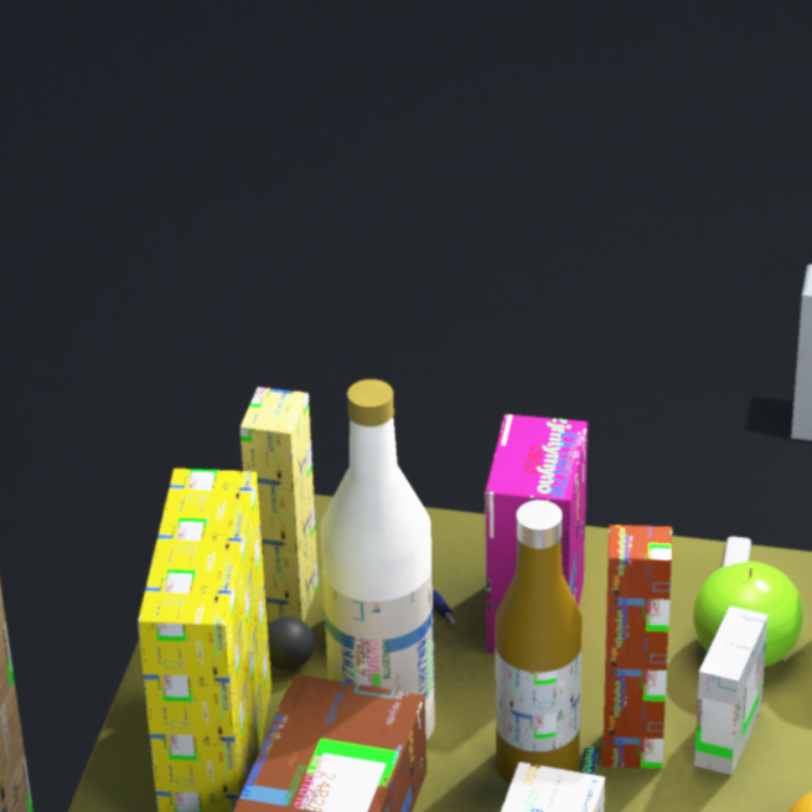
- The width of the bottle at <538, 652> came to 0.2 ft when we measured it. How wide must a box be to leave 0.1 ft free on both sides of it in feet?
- 0.4 ft
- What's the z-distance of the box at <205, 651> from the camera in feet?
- approximately 6.9 ft
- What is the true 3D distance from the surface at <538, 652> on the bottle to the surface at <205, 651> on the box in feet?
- approximately 0.8 ft
